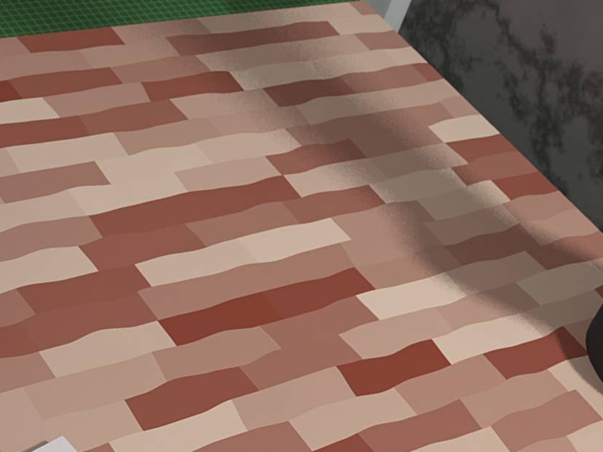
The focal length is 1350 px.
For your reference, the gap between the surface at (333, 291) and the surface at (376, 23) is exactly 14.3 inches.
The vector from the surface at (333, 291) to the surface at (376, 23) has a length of 14.3 inches.
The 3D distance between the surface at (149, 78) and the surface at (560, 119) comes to 14.1 inches.
